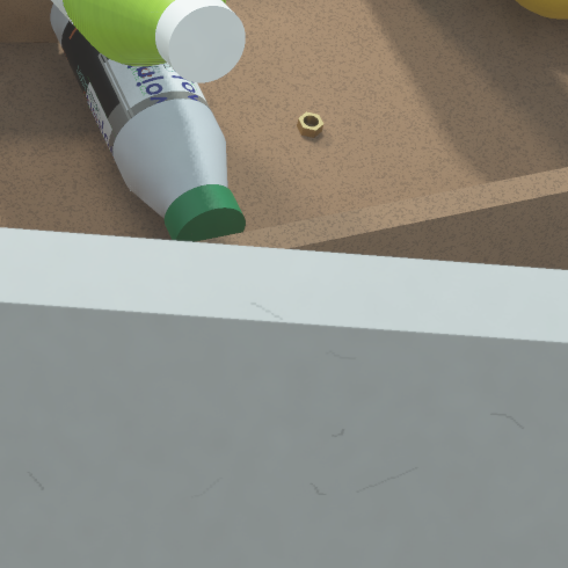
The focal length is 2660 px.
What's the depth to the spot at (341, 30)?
1179 mm.
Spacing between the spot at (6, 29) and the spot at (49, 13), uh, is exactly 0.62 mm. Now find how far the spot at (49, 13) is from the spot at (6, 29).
It looks closer to 20 mm, so I'd double-check that 0.62 mm.
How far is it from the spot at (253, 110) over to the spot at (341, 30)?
68 mm.
